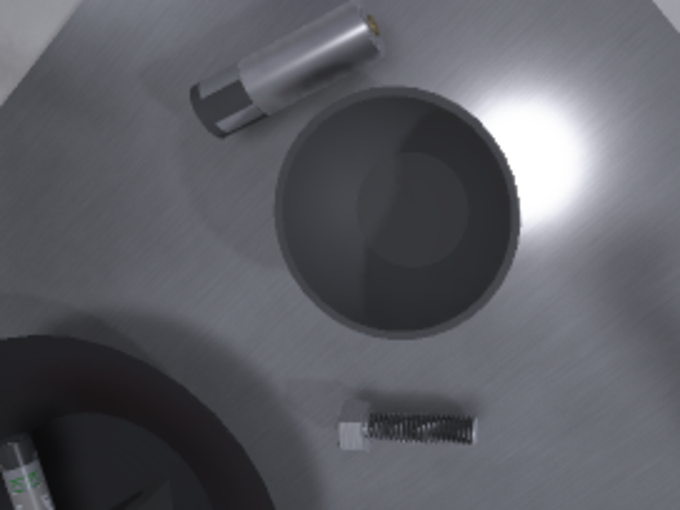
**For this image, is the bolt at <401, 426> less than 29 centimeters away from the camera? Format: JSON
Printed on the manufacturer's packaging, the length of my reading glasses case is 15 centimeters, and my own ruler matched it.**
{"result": true}

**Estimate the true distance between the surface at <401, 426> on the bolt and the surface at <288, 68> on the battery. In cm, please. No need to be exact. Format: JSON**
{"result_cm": 14}

